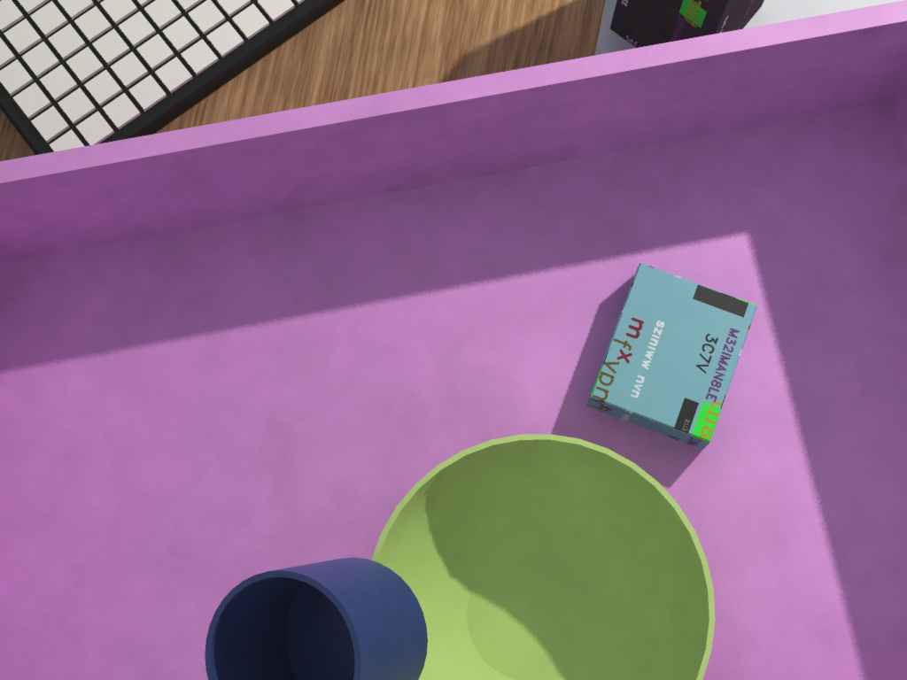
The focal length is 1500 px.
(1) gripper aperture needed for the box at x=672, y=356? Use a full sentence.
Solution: The width across the box at x=672, y=356 works out to 0.071 meters.
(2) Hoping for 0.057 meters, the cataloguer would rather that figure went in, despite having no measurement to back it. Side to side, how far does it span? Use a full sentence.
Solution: The width of the box at x=672, y=356 is 0.071 meters.
